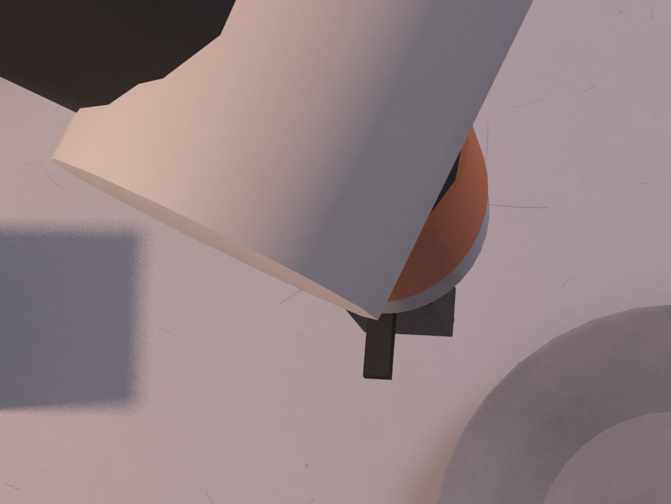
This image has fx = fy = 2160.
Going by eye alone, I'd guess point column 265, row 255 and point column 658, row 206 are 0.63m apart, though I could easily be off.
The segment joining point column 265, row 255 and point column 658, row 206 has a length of 0.53m.
